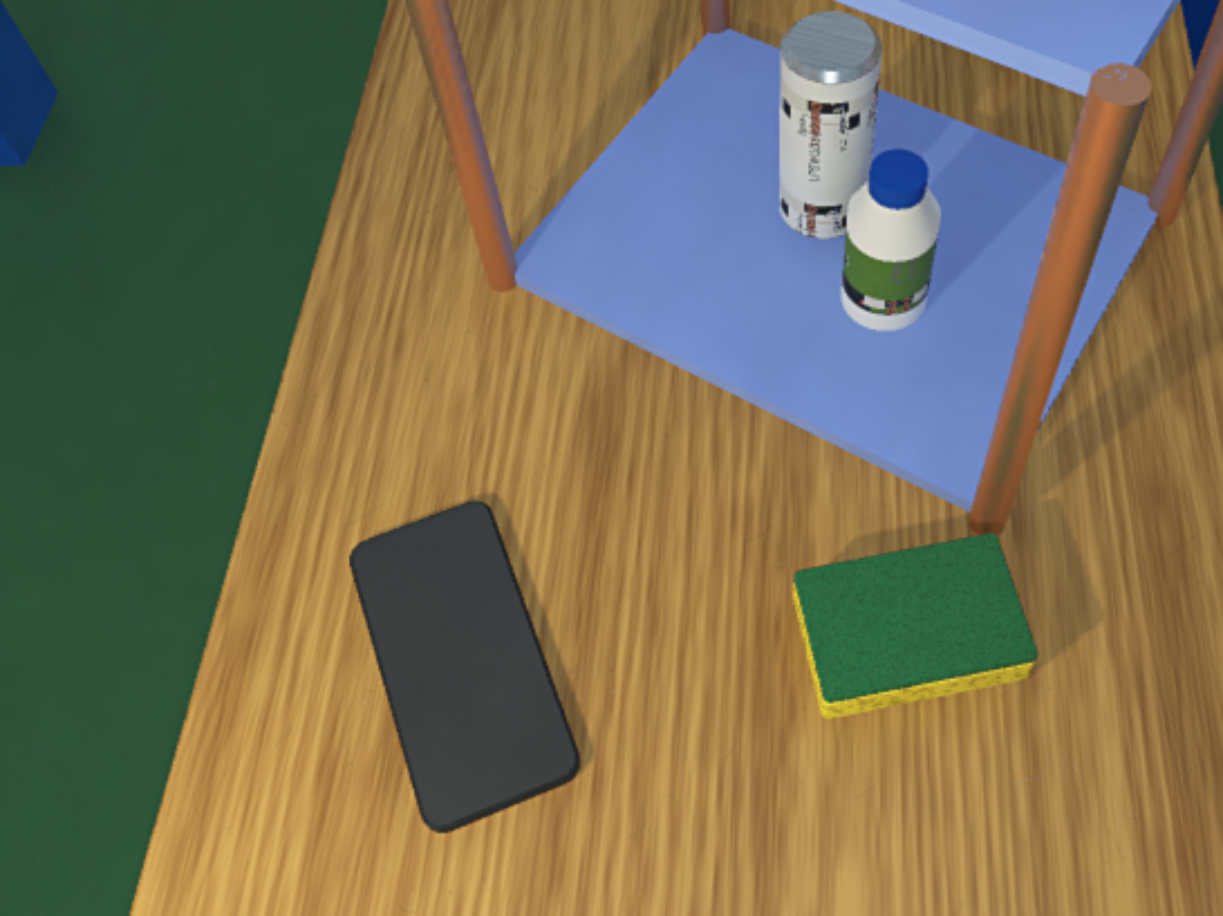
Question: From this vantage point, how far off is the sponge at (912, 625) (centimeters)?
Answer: 62.6 cm

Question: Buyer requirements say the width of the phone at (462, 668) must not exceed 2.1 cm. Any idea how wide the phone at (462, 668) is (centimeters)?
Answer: 7.6 cm

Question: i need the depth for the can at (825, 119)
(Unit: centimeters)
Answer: 69.4 cm

